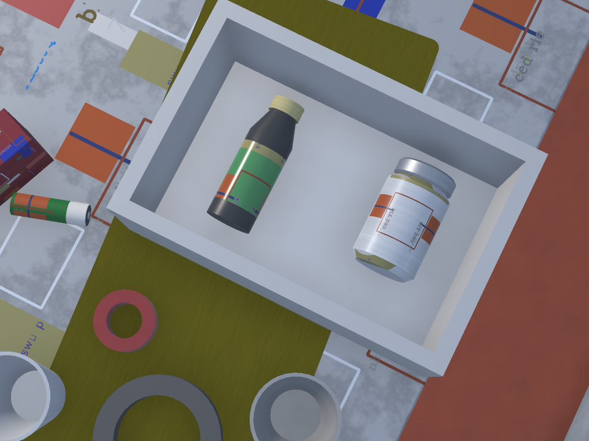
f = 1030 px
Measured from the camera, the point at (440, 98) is 96.7 cm away.
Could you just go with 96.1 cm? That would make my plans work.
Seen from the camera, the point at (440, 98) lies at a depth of 96.7 cm.
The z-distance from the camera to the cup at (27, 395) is 91.9 cm.
